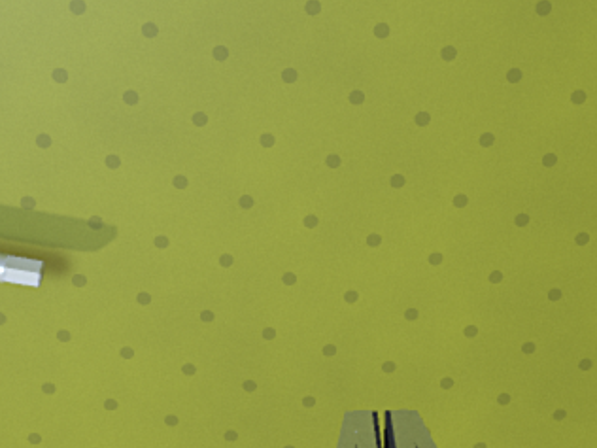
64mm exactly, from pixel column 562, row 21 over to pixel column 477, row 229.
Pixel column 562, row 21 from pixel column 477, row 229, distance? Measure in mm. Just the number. 64
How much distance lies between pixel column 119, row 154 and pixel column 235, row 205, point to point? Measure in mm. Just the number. 35
